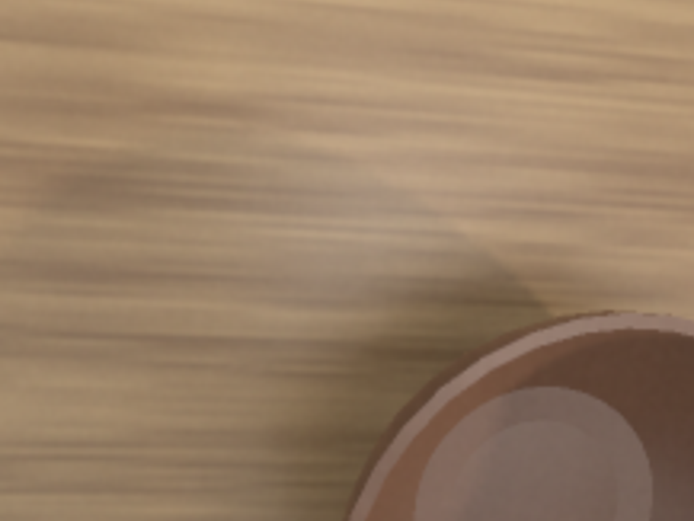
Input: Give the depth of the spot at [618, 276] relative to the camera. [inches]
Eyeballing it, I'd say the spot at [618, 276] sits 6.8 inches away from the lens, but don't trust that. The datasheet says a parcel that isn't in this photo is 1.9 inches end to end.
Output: 8.9 inches.
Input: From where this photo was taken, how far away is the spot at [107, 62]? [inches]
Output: That's 7.8 inches.
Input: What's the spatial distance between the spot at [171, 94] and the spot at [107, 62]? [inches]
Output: It's about 0.6 inches.
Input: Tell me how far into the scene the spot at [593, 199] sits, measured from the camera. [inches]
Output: About 8.8 inches from the camera.
